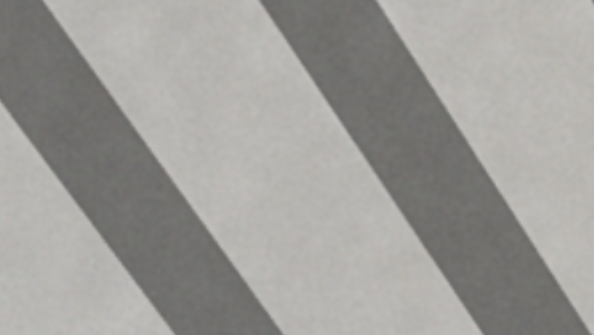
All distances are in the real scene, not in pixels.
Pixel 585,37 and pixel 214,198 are 4.6 cm apart.
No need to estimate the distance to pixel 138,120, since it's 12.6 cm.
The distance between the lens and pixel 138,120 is 12.6 cm.
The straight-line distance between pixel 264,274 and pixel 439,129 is 2.7 cm.
